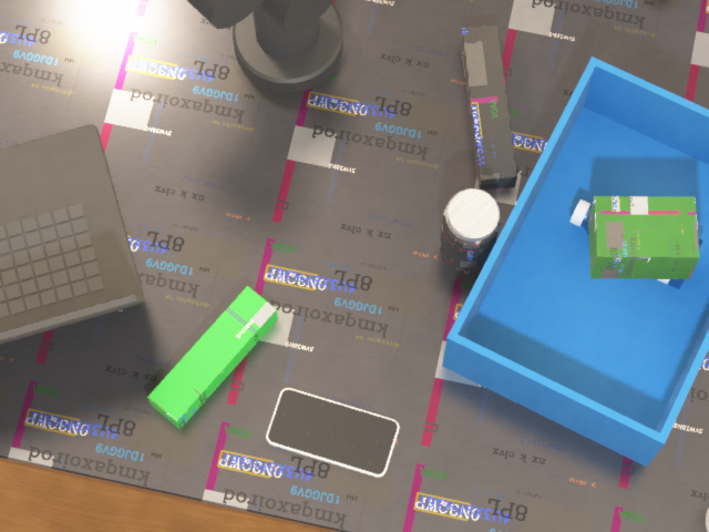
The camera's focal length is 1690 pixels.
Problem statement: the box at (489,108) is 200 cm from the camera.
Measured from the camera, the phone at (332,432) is 191 cm away.
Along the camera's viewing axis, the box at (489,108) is 200 cm out.
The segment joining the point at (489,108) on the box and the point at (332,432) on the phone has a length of 43 cm.
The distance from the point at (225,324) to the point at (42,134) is 34 cm.
